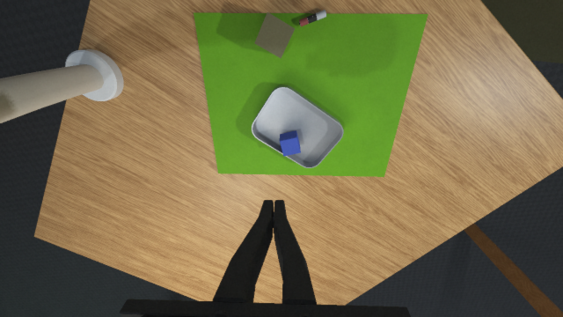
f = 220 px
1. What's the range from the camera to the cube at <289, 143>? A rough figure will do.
17 inches.
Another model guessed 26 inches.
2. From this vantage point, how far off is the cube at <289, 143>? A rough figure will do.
17 inches.
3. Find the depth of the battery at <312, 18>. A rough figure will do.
14 inches.
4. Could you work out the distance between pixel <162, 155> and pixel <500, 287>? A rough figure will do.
106 inches.
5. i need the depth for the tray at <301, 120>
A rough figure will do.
18 inches.
